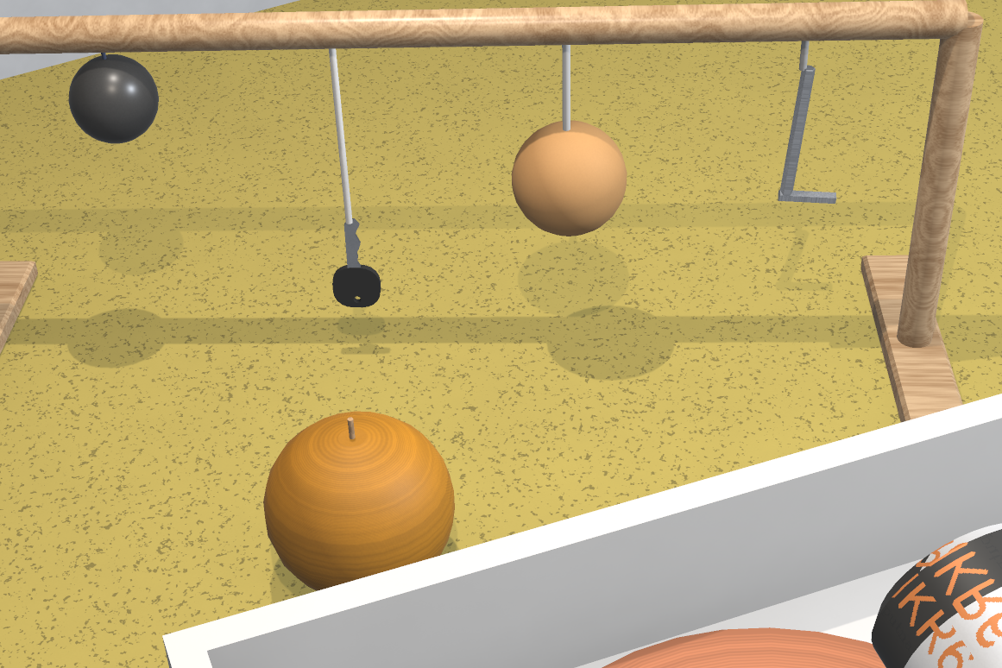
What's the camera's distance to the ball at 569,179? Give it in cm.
Approx. 76.9 cm
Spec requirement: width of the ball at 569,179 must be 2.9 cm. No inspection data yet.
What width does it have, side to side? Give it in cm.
Approx. 5.5 cm
